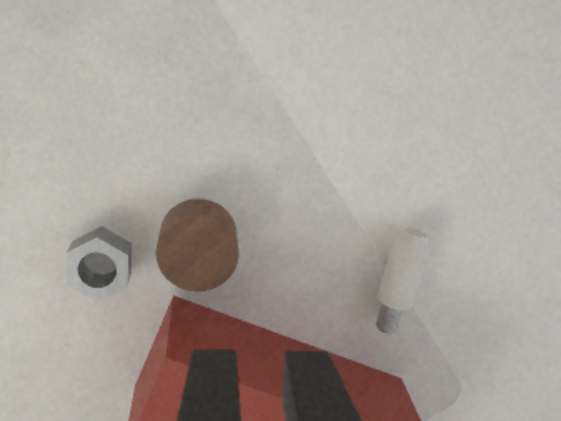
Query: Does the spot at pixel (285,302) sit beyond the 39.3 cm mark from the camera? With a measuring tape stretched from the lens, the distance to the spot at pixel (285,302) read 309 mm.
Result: no
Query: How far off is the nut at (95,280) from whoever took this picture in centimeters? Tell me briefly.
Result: It's 29 cm away.
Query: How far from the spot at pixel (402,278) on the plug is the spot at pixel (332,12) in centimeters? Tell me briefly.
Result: Straight line: 11.4 cm.
